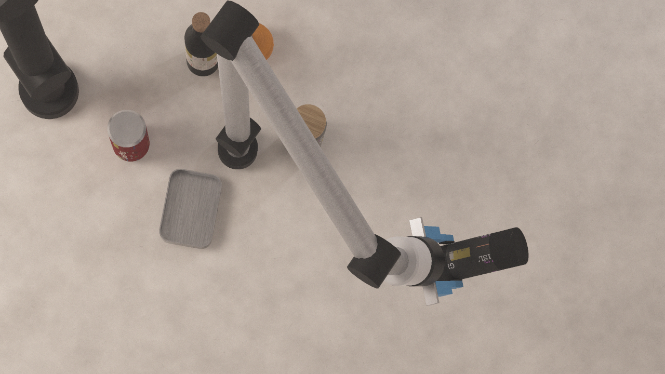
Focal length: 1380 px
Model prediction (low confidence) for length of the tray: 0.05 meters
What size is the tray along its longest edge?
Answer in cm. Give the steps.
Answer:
Depth ~ 245.0 cm
Endpoints: (183, 246), (197, 171)
Size in pixels = sqrt((197 - 183)**2 + (246 - 171)**2) = 76 px
Physical size = depth * size in pixels / focal length = 245.0 * 76 / 1380 = 13.5 cm
